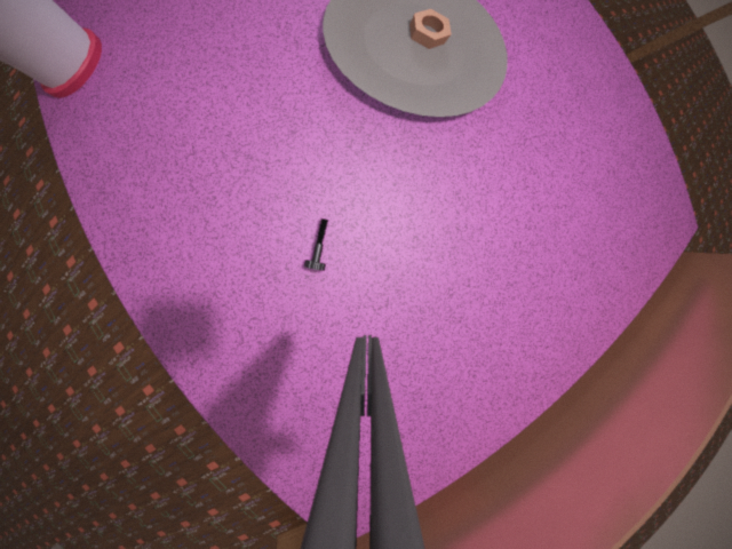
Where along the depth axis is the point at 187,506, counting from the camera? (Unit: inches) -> approx. 46.8 inches
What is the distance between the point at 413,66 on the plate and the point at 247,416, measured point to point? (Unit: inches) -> approx. 15.5 inches
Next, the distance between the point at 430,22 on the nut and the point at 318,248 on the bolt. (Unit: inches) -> approx. 10.8 inches
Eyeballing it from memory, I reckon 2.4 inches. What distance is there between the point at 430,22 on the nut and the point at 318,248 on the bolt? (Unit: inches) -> approx. 10.8 inches
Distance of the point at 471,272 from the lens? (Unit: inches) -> approx. 13 inches
